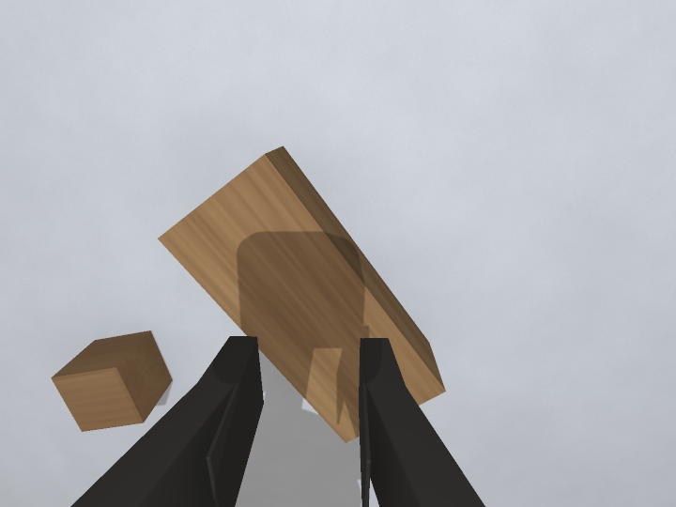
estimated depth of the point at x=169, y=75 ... 0.14 metres
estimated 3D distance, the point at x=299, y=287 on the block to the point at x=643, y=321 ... 0.158 metres
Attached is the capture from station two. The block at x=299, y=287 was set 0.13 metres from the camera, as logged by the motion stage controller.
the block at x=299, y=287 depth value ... 0.13 metres
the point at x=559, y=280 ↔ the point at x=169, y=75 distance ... 0.178 metres
